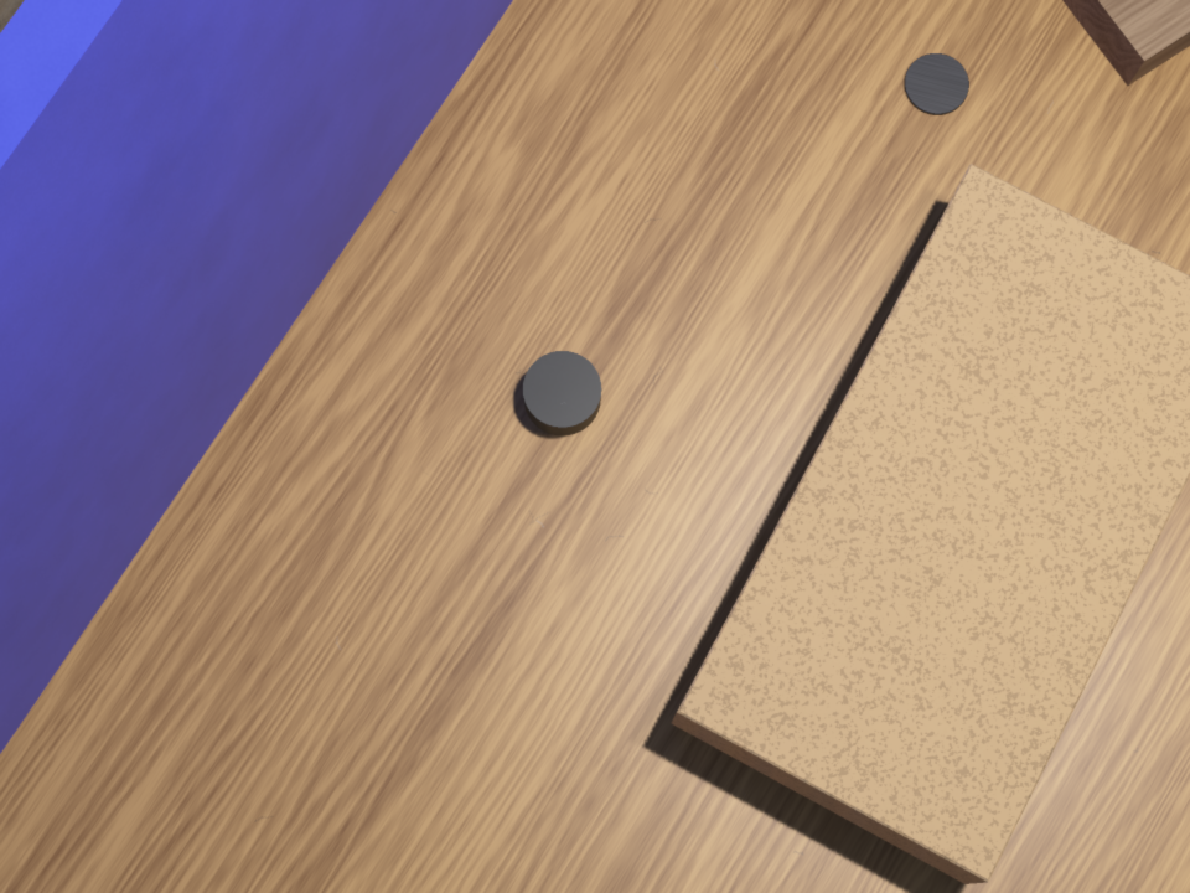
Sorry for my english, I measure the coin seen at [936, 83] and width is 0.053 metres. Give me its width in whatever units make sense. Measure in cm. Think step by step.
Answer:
Actual span ~ 5.3 cm (from the question)
Answer: 5.3 cm
